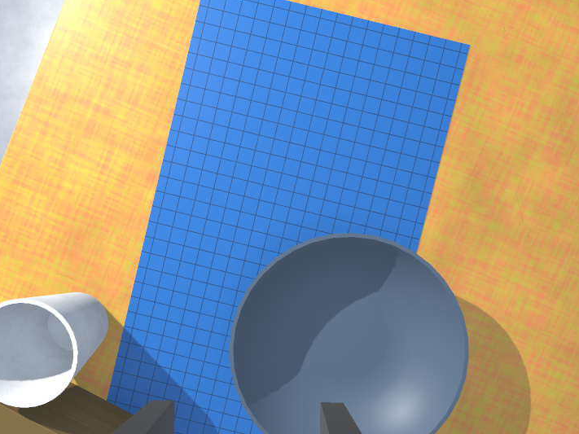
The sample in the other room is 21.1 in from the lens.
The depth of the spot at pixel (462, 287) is 15.1 in.
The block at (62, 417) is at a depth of 13.6 in.
